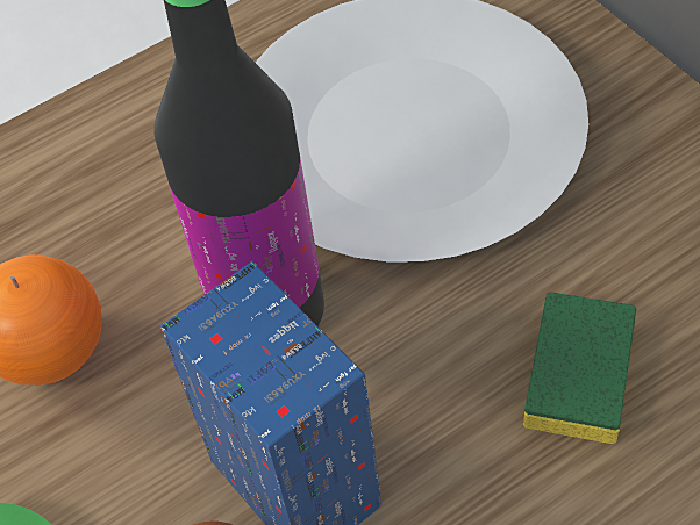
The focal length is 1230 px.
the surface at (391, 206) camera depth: 85.3 cm
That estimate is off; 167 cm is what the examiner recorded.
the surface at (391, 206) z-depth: 167 cm
